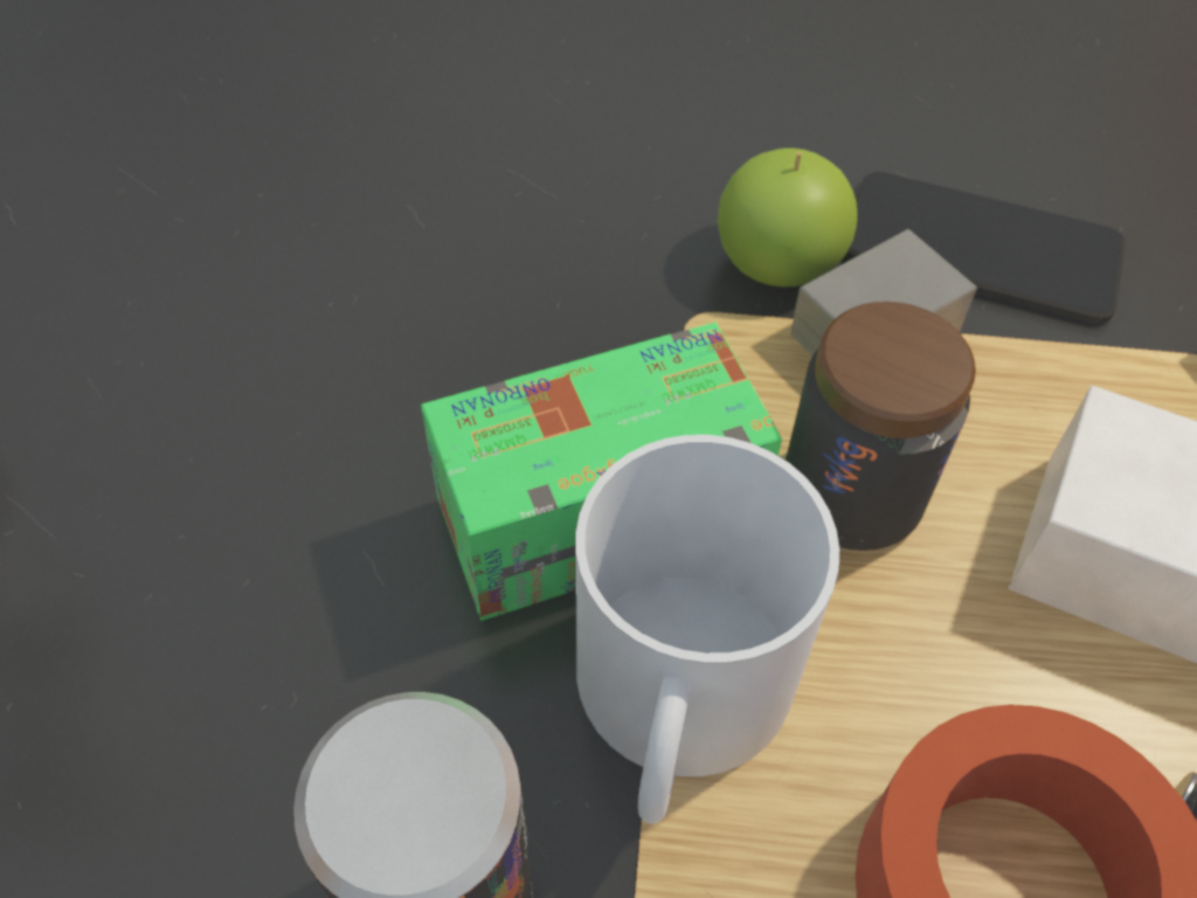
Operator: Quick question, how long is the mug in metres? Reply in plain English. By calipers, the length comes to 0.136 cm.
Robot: That 0.136 cm doesn't fit this picture. I'd estimate 0.136m.
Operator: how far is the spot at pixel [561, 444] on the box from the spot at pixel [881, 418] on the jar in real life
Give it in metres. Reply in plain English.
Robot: Just about 0.126m.
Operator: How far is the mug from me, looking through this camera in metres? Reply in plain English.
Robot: 0.519m, roughly.
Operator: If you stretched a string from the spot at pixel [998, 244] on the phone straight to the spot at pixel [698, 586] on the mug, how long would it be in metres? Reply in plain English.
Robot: Somewhere around 0.268m.
